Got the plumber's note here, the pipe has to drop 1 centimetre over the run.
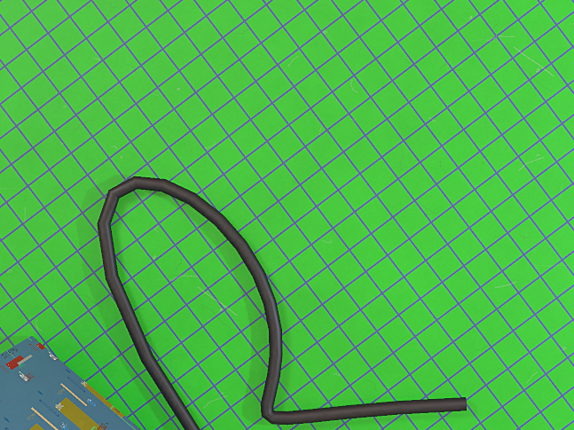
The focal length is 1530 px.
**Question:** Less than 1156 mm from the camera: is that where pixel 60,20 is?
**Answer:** yes

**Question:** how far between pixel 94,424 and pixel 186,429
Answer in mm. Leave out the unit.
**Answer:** 60

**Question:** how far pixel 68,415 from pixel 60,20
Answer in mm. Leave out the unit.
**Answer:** 189

